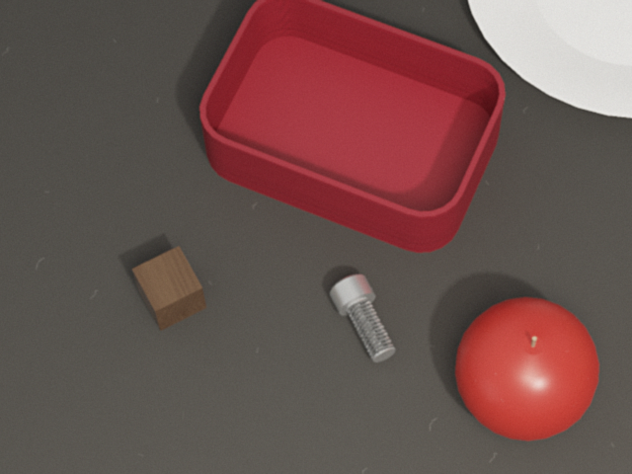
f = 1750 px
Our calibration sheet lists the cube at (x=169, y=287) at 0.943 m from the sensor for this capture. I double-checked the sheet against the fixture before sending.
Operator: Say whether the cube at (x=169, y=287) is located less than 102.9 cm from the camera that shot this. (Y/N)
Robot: Y
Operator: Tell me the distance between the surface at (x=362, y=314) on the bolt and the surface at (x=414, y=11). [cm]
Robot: Around 20.6 cm
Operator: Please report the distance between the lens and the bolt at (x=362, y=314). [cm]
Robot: Around 94.7 cm
